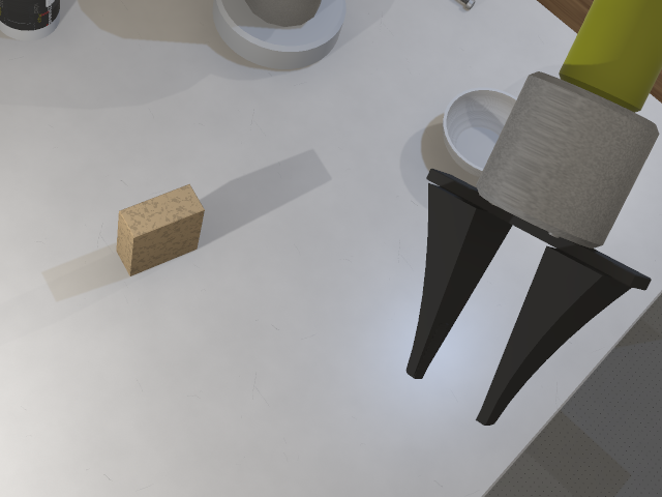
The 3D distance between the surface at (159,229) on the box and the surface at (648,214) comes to 483 mm.
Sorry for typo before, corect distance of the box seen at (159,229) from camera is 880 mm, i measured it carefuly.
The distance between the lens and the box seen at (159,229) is 880 mm.
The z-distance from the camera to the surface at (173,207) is 888 mm.
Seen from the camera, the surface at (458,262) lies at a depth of 512 mm.
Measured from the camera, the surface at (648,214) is 1068 mm away.
